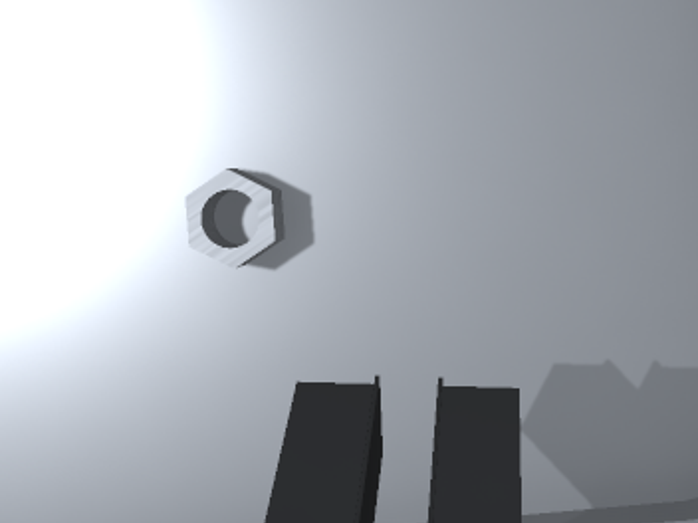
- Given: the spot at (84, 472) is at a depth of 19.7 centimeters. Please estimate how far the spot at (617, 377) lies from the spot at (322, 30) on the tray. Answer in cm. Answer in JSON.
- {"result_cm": 7.6}
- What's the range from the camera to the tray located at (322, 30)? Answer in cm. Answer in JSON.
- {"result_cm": 18.4}
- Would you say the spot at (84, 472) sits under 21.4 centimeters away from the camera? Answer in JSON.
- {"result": true}
